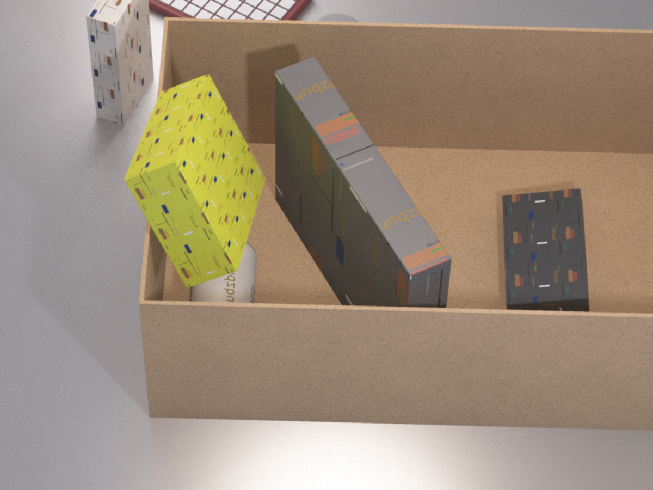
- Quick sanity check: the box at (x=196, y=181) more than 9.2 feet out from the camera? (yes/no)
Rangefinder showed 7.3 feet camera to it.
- No.
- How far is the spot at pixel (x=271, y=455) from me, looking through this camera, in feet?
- 7.7 feet.
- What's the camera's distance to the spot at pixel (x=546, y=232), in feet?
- 8.2 feet.
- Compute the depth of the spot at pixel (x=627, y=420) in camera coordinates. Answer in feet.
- 7.8 feet.
